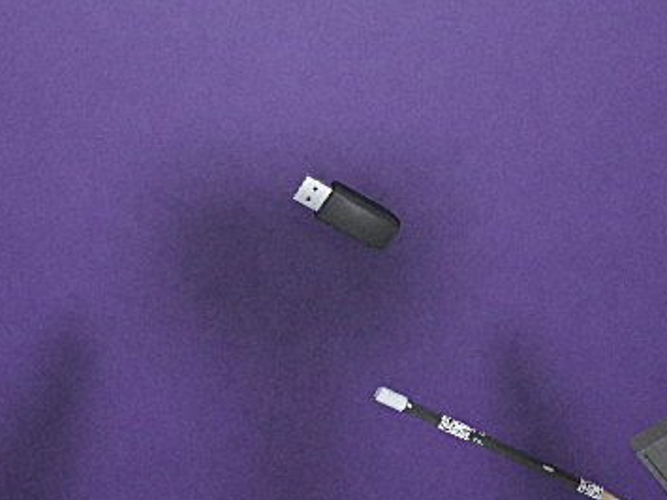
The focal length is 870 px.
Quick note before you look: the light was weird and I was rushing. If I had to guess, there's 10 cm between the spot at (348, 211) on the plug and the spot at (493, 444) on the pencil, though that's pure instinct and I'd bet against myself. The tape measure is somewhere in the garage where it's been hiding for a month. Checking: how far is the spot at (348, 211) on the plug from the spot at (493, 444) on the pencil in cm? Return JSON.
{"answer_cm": 15}

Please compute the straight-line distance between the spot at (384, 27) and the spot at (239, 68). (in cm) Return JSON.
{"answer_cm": 6}

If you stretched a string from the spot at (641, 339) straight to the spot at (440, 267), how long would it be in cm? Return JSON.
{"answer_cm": 10}

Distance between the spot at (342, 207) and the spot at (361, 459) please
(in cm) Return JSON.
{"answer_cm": 14}

